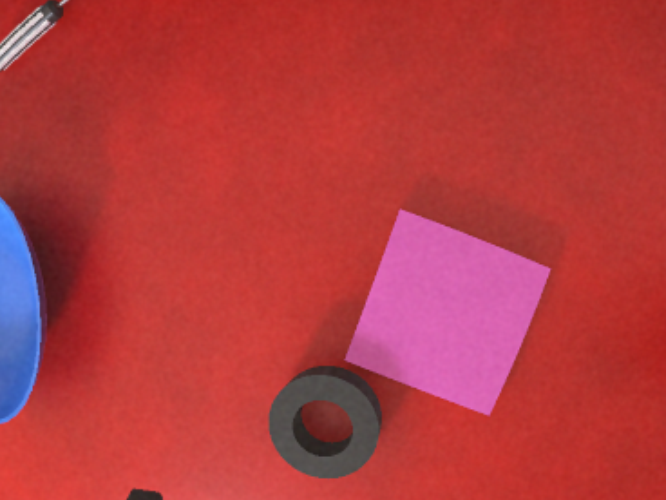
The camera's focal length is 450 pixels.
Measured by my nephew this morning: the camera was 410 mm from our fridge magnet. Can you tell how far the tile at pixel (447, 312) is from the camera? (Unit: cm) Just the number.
21.5
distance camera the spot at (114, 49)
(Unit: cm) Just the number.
26.3
